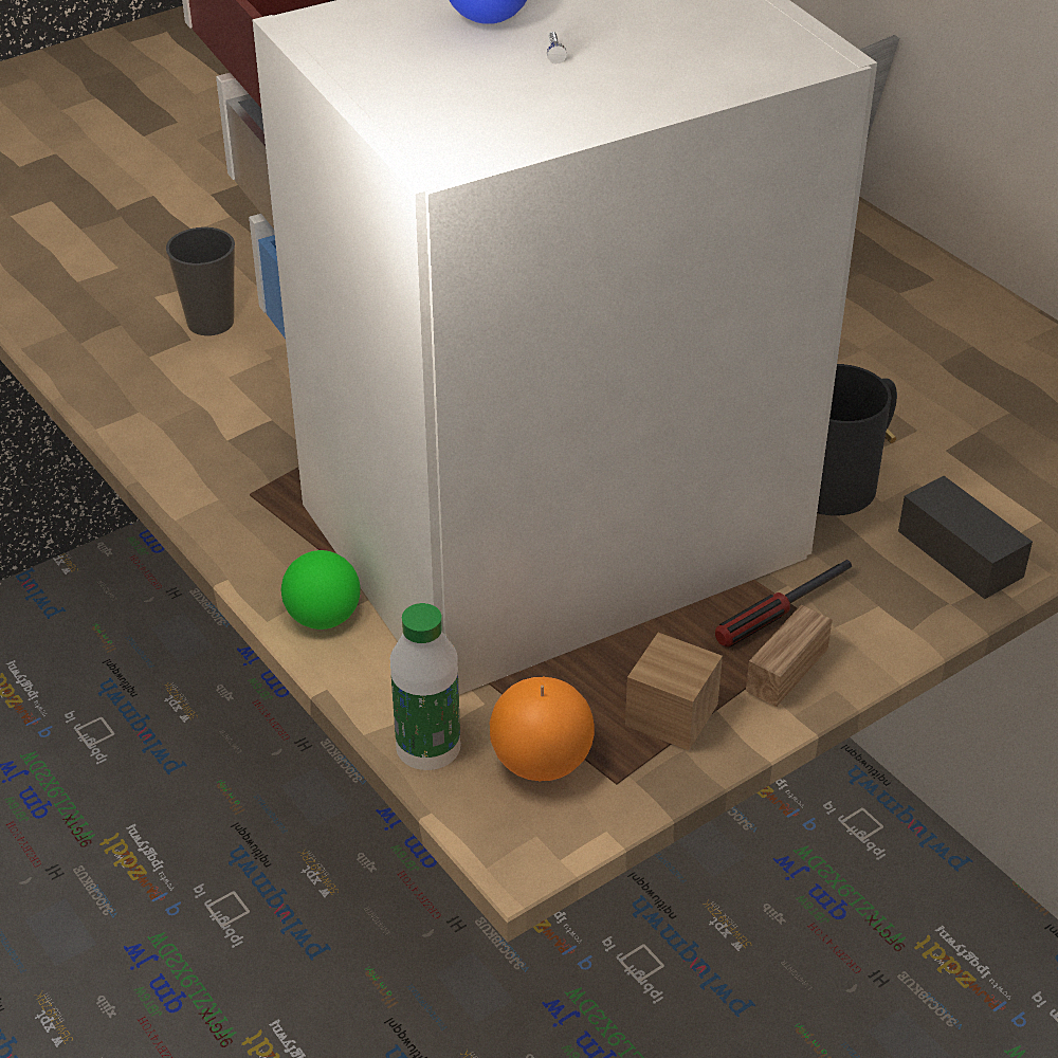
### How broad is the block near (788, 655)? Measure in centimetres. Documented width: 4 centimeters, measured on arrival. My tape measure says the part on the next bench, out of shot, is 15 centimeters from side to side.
4 centimeters

